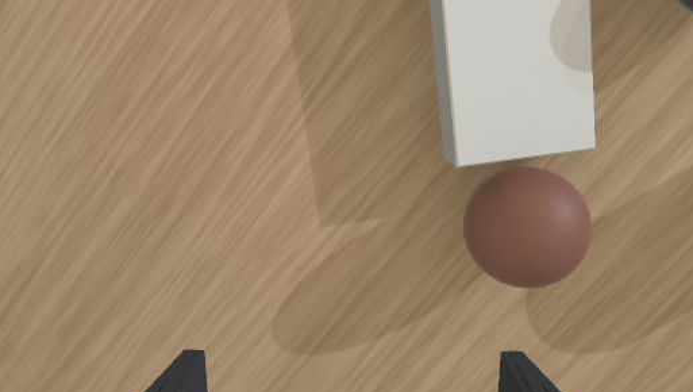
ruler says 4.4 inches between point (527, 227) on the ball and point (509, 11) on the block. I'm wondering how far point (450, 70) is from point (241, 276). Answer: 7.2 inches
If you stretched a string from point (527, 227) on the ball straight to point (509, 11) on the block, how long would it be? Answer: 4.4 inches
